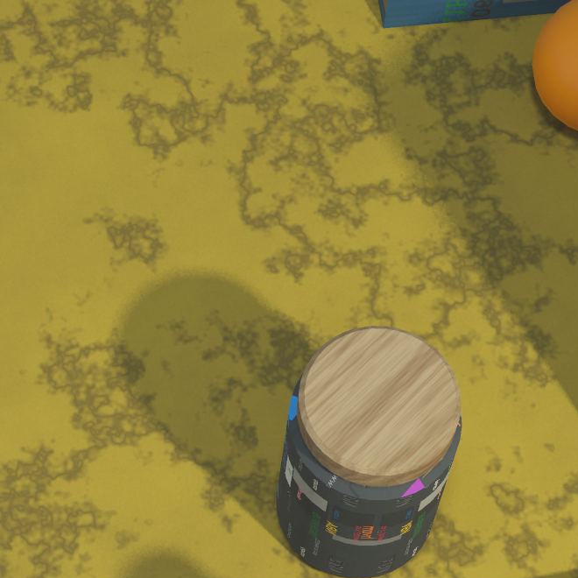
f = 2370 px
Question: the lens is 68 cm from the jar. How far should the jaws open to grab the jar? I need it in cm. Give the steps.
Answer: Depth ~ 68.0 cm, as given
Edge pixels: (286, 426), (446, 477)
Apparent span = sqrt((446 - 286)**2 + (477 - 426)**2) = 168 px
True span = depth * apparent span / focal length = 68.0 * 168 / 2370 = 4.8 cm
